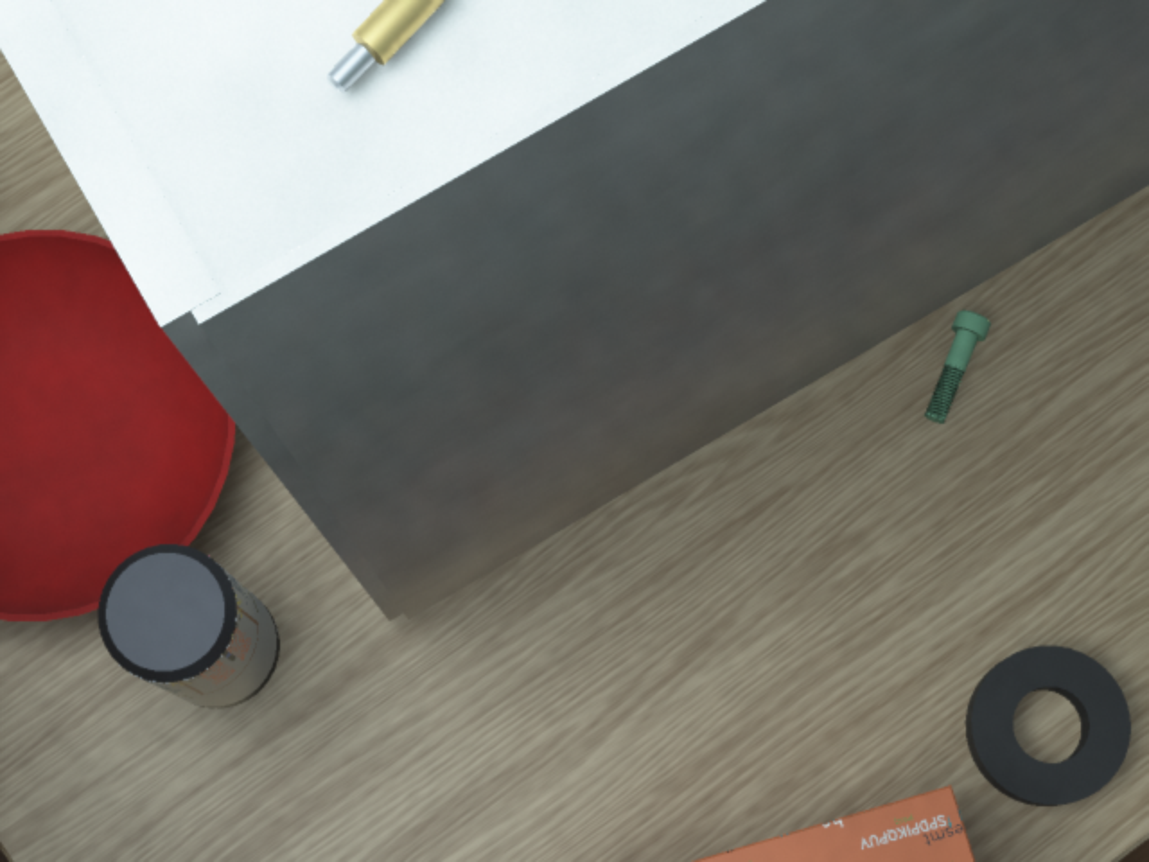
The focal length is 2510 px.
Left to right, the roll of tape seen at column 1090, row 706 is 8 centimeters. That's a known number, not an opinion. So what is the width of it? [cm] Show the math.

Actual span ≈ 8.0 cm (given)
So the width is 8.0 cm.
